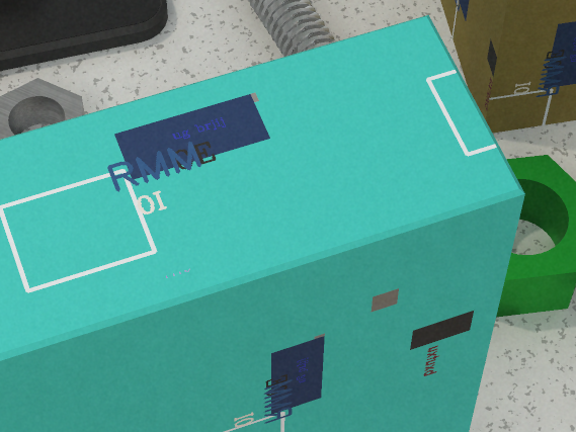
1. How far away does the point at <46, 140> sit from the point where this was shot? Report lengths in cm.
Around 26.3 centimeters
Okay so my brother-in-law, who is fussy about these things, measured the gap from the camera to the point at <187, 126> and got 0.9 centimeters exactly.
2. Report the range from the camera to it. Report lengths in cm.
Roughly 26.5 centimeters. The 0.9 centimeters figure must have the wrong number or unit.
